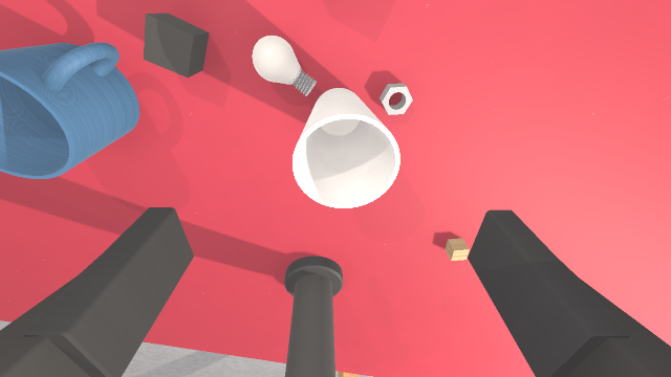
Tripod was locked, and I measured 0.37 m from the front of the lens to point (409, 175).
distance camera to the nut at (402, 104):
0.301 m
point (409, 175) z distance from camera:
0.37 m
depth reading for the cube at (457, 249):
0.429 m
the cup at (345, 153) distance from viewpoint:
0.294 m
